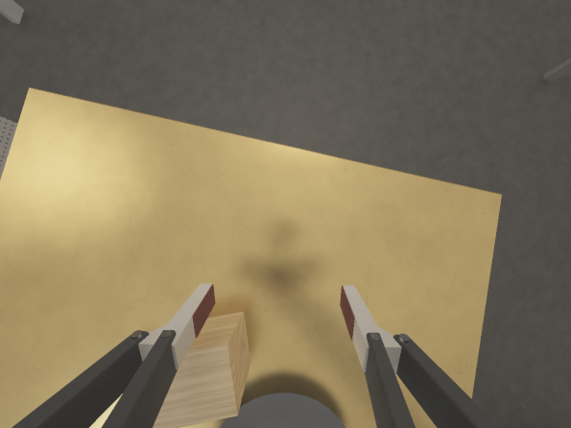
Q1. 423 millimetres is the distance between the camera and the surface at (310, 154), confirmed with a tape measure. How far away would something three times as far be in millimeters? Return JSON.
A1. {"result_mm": 1269}

